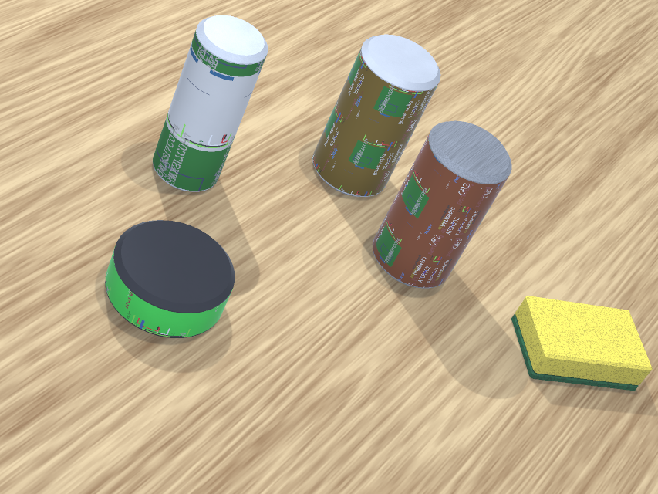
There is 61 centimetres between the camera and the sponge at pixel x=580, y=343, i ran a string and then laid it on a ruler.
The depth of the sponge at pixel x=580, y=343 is 61 centimetres.
